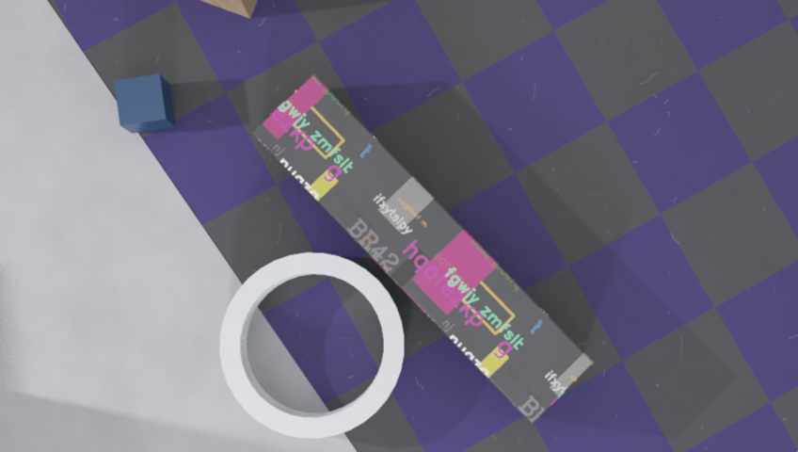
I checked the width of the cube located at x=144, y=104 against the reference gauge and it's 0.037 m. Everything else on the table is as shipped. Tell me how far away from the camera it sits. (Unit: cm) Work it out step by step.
Actual span ≈ 3.7 cm (from the question)
Opposite edges: (118, 107), (171, 99)
Span in pixels = √((171 − 118)² + (107 − 99)²) = 54 px
Focal length ≈ 1020 px
Depth = focal length × actual span / span in pixels = 1020 × 3.7 / 54 = 69.9 cm
